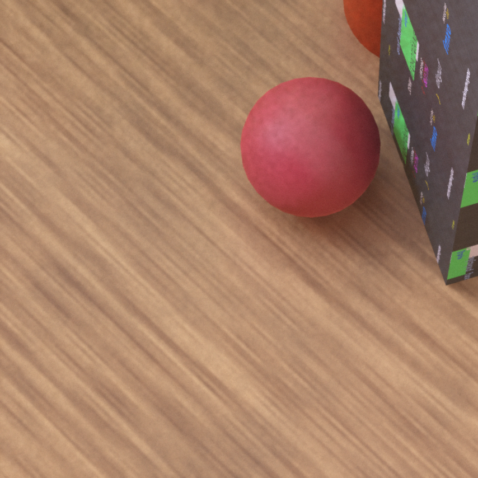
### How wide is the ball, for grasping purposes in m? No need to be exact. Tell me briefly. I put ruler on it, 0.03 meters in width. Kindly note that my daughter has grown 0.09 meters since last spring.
The ball measures 0.03 meters across.

